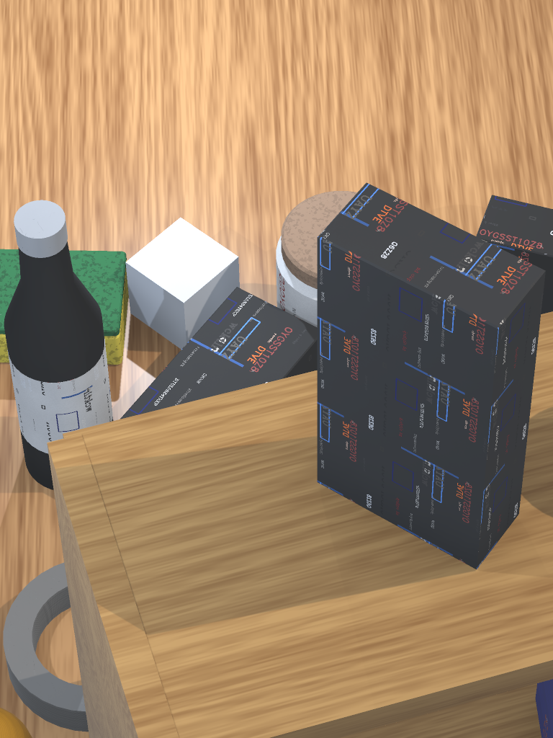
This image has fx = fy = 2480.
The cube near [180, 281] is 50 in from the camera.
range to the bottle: 45 in
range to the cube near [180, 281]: 50 in
